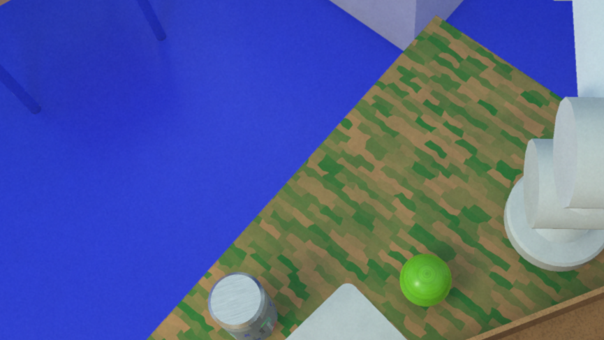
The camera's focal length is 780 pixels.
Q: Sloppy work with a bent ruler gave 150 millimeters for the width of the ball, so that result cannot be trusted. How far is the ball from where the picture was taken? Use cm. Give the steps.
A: Physical span ~ 6.4 cm
Opposite edges: (400, 279), (451, 279)
Span in pixels = 451 - 400 = 51 px
Distance = focal length * physical span / span in pixels = 780 * 6.4 / 51 = 97.9 cm
